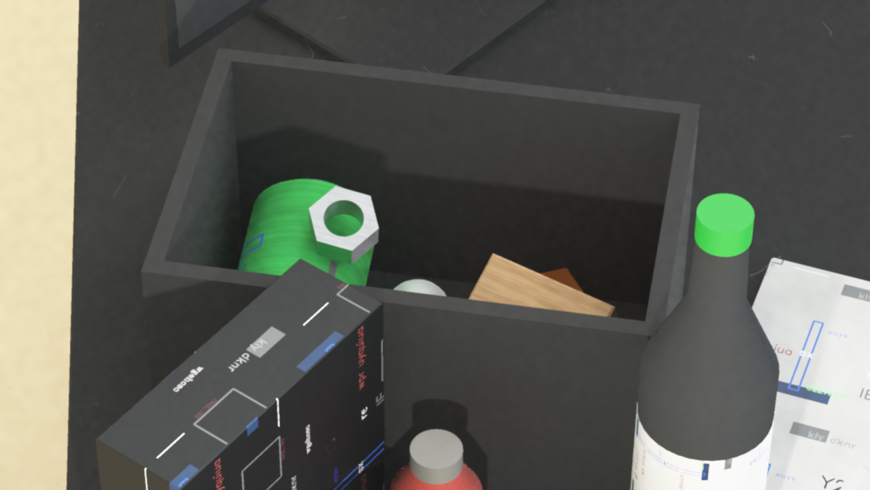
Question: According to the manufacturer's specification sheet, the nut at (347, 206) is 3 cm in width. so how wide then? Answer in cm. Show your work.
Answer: Actual span ≈ 3.0 cm (as stated)
So the width is 3.0 cm.
